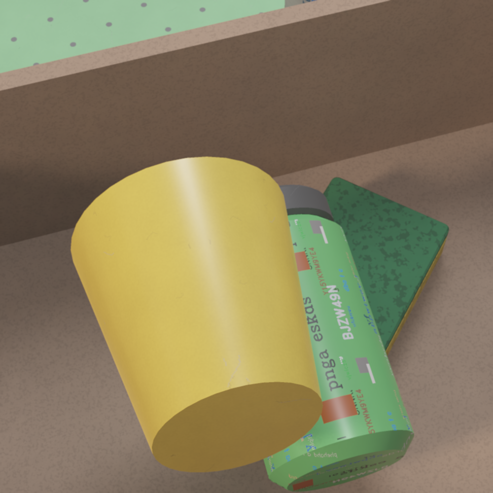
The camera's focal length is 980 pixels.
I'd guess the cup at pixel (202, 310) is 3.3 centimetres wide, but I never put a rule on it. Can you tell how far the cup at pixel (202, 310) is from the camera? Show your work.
Physical size: about 7.3 cm
Opposite edges: (103, 333), (302, 295)
Apparent size = sqrt((302 - 103)^2 + (333 - 295)^2) = 203 px
Distance = focal length * physical size / apparent size = 980 * 7.3 / 203 = 35.2 cm
